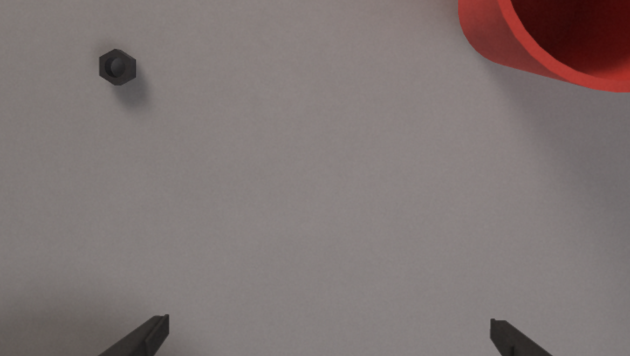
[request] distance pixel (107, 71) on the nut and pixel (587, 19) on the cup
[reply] ~19.1 cm
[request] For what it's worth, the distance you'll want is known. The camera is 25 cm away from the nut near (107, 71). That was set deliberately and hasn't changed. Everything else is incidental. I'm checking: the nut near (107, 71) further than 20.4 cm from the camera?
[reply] Yes
